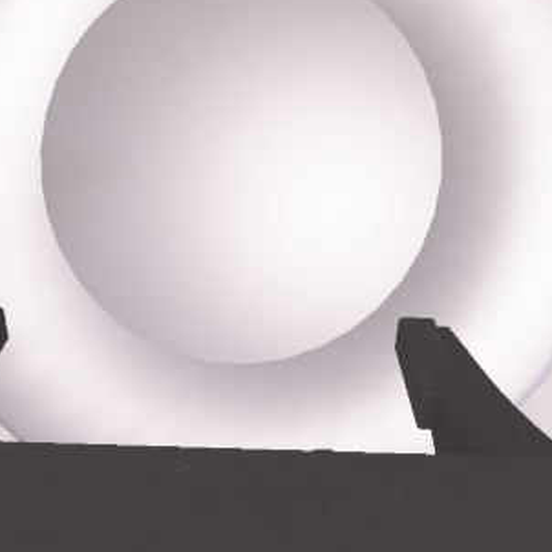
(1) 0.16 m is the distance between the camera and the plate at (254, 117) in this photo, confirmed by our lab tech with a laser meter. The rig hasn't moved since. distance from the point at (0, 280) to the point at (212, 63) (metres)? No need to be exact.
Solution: 0.07
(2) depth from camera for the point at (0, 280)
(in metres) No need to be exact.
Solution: 0.16
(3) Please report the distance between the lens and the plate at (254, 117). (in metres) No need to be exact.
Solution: 0.16
